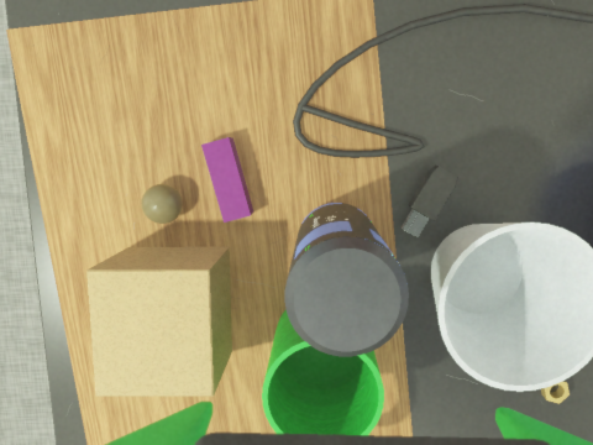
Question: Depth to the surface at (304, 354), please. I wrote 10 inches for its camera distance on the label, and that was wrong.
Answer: 14 inches.

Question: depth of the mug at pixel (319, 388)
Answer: 13.7 inches.

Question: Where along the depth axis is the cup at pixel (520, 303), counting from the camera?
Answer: 13.1 inches.

